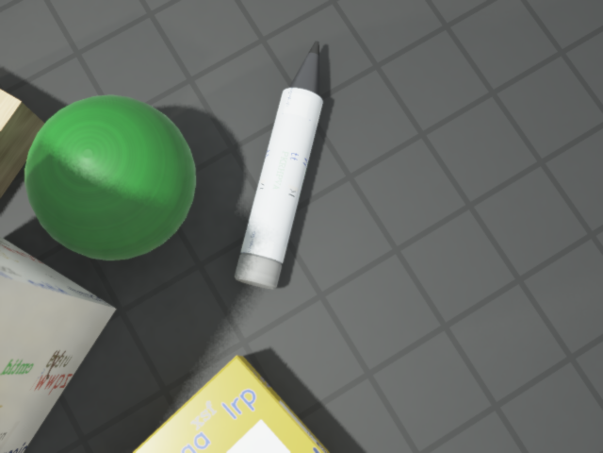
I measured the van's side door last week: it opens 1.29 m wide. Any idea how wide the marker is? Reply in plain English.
Somewhere near 0.018 m.
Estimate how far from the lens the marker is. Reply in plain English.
Close to 0.291 m.
